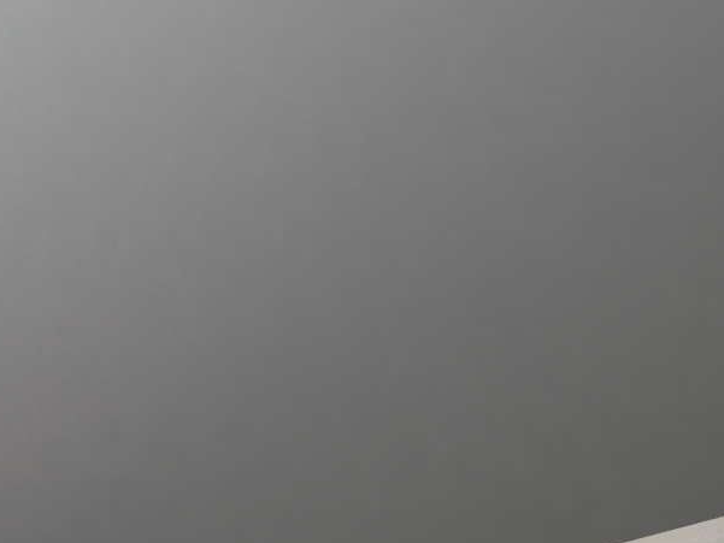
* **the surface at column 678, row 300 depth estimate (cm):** 62
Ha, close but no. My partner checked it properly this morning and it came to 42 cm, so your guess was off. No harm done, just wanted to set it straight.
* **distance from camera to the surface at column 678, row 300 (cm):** 42
